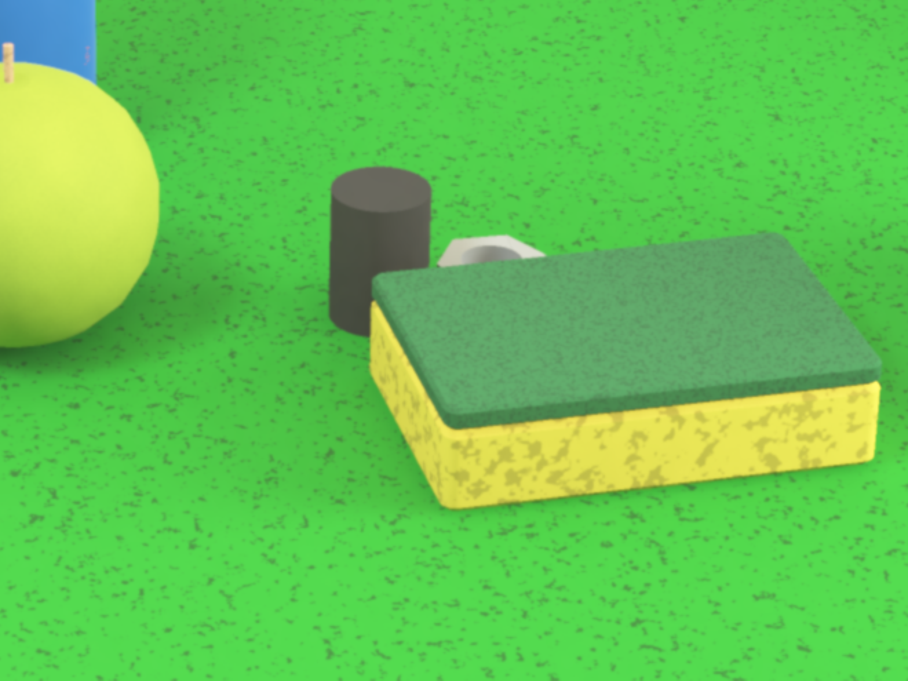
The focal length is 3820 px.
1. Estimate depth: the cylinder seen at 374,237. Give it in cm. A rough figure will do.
99 cm
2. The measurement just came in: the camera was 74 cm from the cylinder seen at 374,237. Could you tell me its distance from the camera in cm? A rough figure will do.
74 cm
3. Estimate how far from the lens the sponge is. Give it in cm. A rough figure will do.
69 cm
